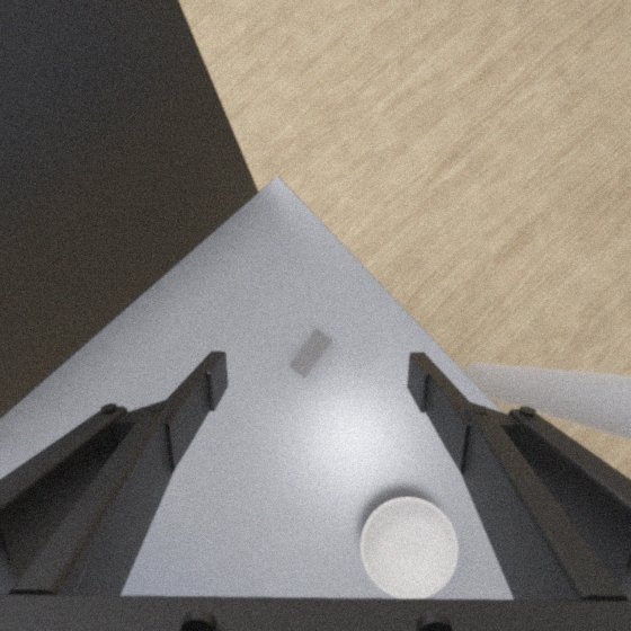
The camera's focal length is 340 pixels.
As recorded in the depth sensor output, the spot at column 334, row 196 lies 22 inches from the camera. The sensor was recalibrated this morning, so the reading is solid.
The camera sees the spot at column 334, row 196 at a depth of 22 inches.
